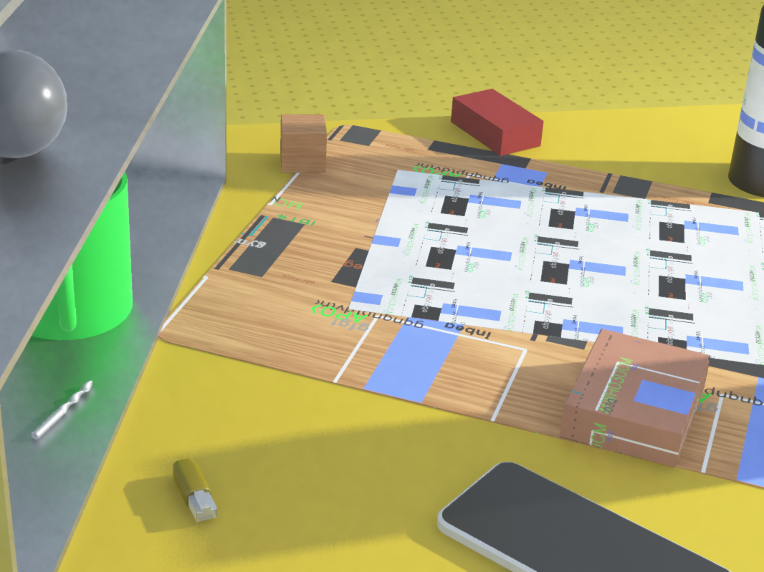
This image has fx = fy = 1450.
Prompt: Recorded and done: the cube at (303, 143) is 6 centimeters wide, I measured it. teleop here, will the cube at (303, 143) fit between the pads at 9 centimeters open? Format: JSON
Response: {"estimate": true}

